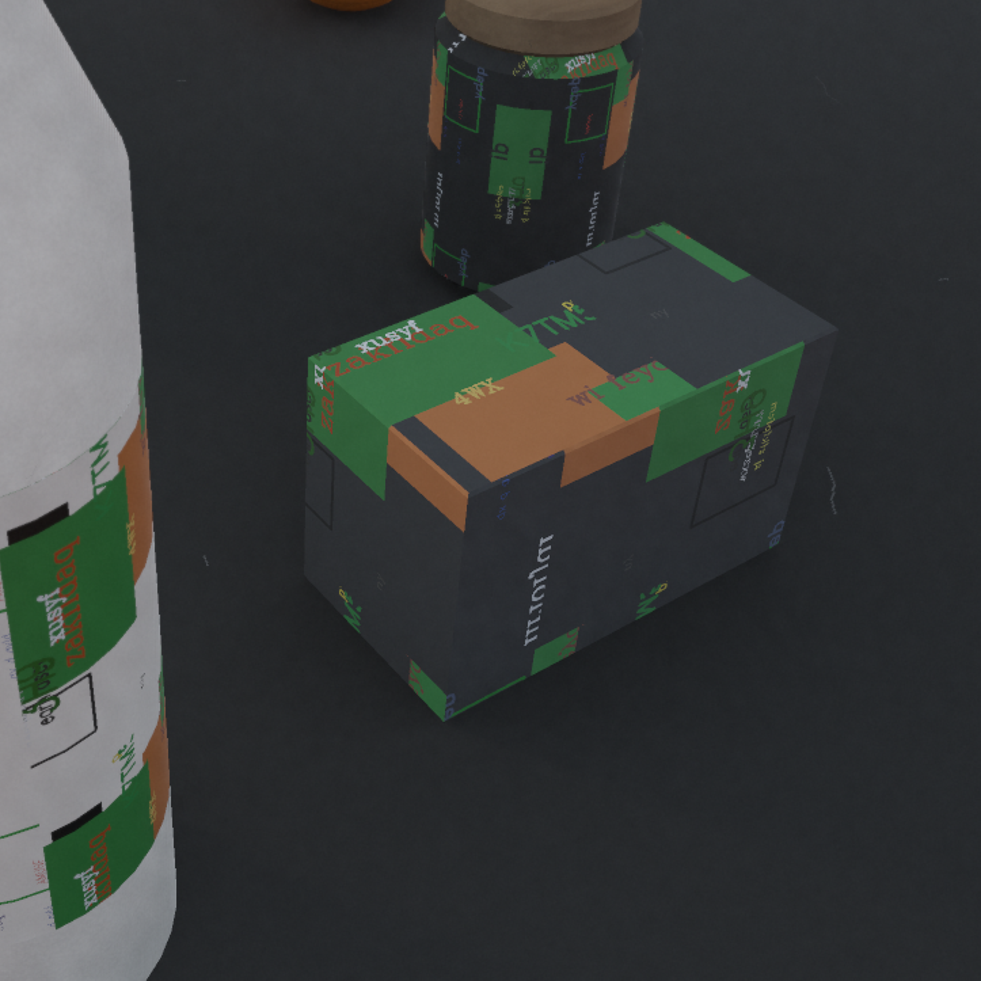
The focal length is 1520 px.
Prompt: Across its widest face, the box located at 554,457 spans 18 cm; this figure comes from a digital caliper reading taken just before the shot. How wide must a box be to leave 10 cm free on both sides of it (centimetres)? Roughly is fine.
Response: 38 cm

